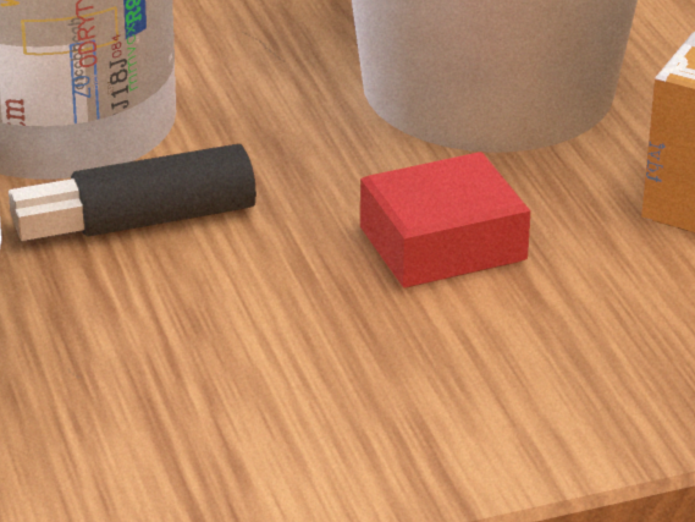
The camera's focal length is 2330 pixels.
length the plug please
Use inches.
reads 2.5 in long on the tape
2.5

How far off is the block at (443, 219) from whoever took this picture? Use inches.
22.9

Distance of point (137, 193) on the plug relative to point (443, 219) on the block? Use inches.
3.2

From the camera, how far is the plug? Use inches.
23.6

